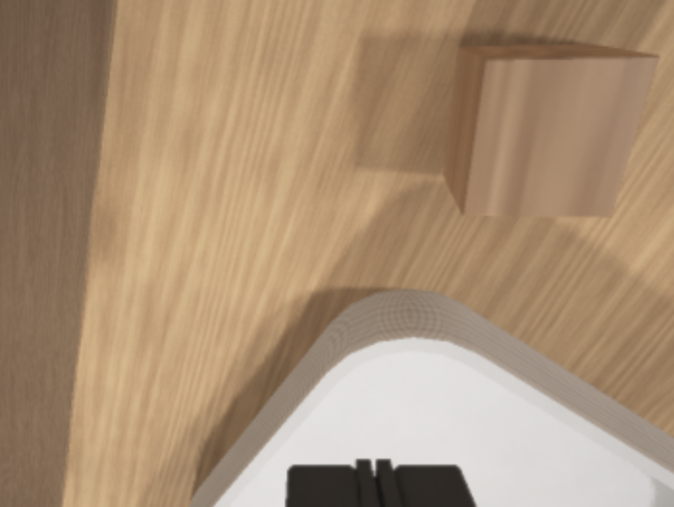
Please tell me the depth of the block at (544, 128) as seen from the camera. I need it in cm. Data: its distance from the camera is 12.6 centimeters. 12.6 cm.
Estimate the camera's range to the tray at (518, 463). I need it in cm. Depth: 21.5 cm.
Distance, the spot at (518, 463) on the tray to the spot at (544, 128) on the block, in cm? It comes to 15.2 cm.
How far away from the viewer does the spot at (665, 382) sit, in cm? The camera is 19.9 cm from the spot at (665, 382).
